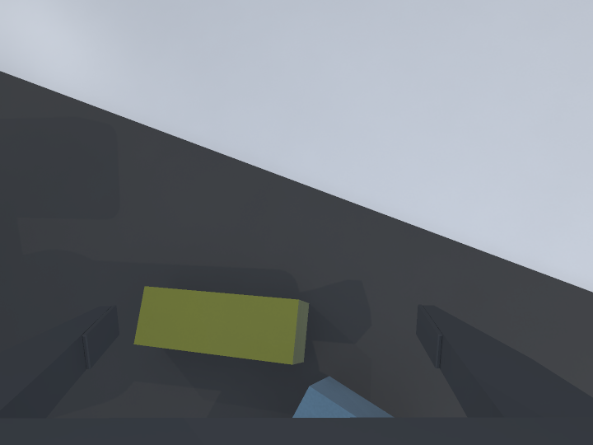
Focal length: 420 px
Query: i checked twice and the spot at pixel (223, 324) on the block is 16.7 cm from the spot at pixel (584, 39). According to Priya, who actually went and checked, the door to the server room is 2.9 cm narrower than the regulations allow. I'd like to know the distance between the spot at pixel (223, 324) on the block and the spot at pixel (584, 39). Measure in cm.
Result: It comes to 16.7 cm.
